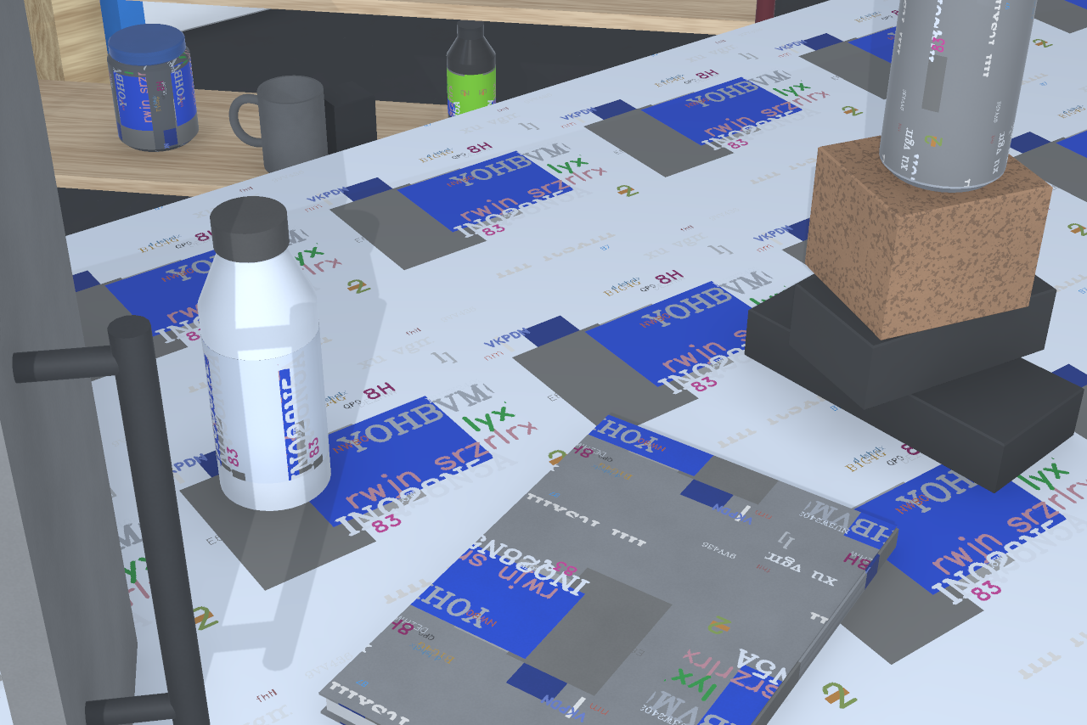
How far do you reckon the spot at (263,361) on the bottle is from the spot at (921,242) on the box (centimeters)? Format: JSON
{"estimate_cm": 27.3}
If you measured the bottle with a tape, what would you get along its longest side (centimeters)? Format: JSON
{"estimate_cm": 13.6}
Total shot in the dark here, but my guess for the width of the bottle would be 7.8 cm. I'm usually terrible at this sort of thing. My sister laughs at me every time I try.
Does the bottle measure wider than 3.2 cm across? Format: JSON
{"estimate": true}
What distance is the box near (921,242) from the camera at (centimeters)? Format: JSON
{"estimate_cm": 69.6}
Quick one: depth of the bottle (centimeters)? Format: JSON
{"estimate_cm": 67.4}
